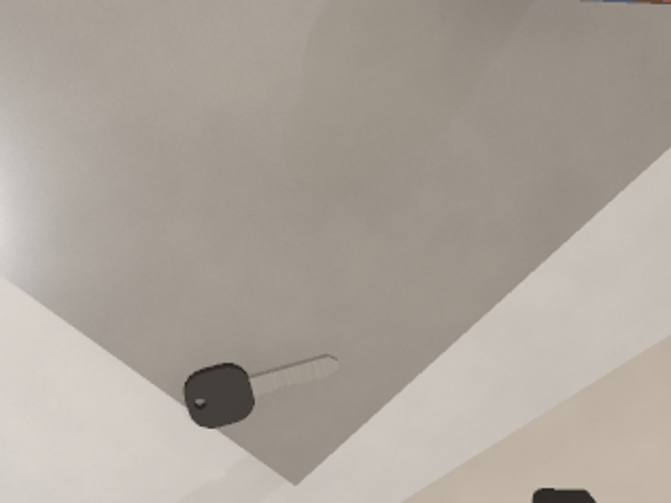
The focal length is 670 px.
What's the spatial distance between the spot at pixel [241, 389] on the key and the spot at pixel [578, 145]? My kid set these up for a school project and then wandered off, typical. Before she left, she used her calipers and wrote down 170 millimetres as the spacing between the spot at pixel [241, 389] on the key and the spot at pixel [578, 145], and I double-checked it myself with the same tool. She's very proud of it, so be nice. 170 millimetres.
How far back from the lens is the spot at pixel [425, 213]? Roughly 274 millimetres.
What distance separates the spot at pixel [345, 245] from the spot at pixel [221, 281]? Roughly 51 millimetres.
